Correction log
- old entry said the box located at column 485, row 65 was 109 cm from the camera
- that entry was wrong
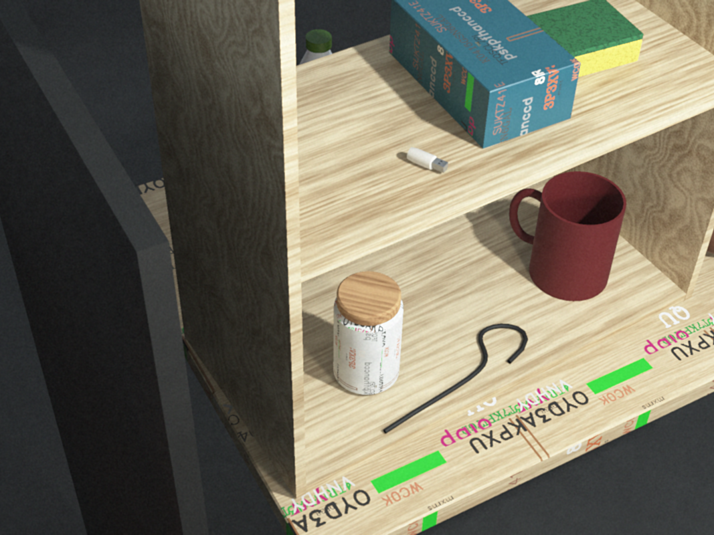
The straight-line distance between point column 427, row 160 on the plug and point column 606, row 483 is 115 cm.
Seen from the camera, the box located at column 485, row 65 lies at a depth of 98 cm.
